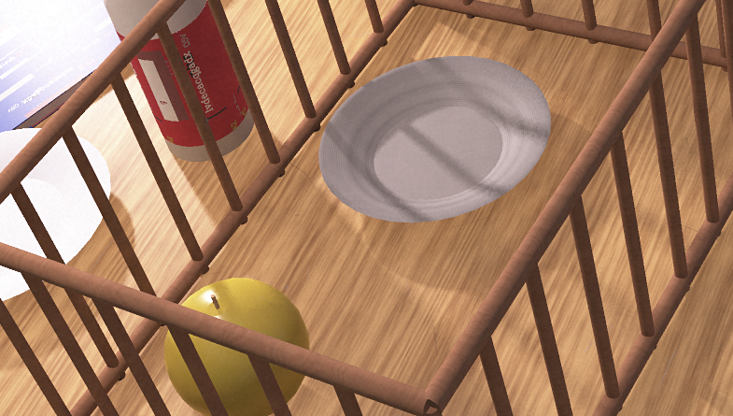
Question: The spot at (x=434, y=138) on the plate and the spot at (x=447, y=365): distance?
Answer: Around 15 in

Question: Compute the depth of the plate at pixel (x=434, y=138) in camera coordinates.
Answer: Around 41.5 in

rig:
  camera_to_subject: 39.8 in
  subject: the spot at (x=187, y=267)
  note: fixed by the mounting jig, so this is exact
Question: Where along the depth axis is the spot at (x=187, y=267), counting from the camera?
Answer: 39.8 in

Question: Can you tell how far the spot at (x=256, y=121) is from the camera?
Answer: Around 40.7 in

